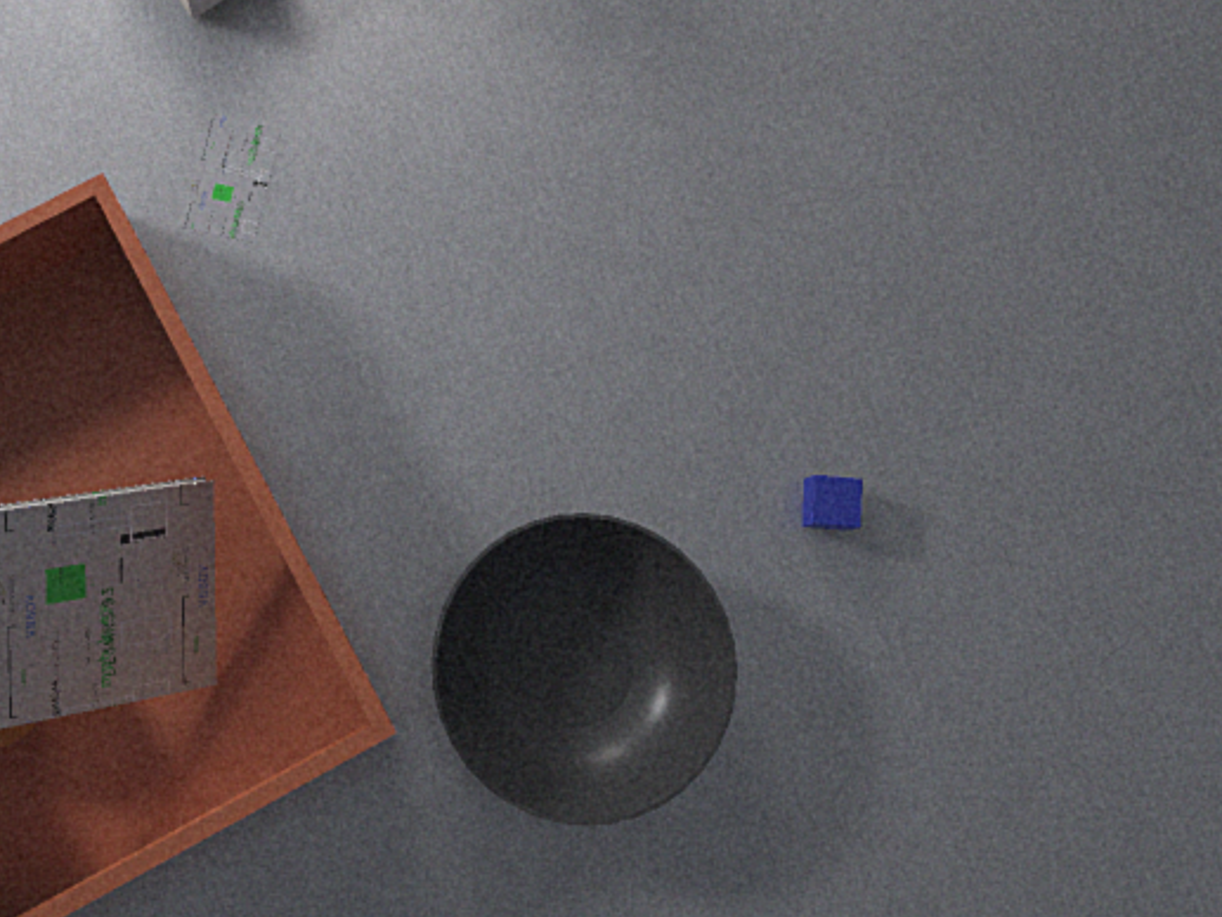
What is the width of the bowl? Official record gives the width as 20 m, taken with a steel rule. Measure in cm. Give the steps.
20 m can't be right, so I'll go by the picture.
Depth: about 126.3 cm
Edge pixels: (475, 560), (694, 779)
Size in the image = sqrt((694 - 475)^2 + (779 - 560)^2) = 310 px
Focal length: about 1950 px
Actual size = depth * size in the image / focal length = 126.3 * 310 / 1950 = 20.1 cm
